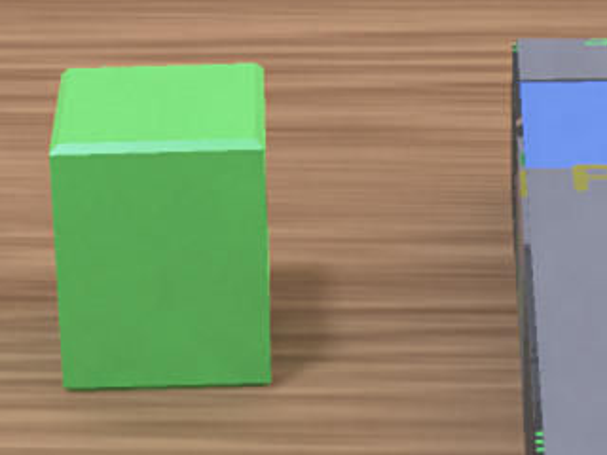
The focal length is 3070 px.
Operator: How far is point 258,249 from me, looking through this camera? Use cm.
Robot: 49.9 centimetres
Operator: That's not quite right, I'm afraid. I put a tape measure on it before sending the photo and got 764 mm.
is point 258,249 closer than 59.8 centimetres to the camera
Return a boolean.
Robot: False
